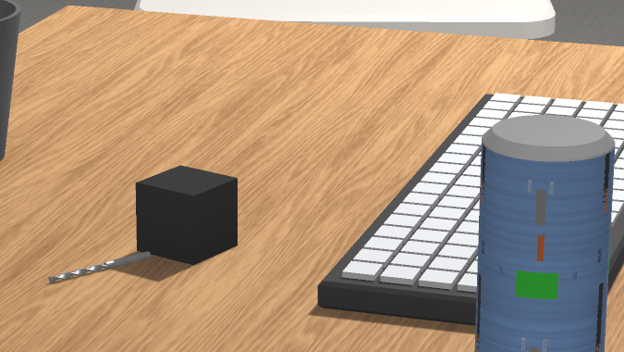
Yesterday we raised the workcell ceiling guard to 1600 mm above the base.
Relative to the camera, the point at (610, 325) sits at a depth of 1079 mm.
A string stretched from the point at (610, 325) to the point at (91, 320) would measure 247 mm.
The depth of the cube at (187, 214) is 1148 mm.
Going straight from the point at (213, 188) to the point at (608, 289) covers 205 mm.
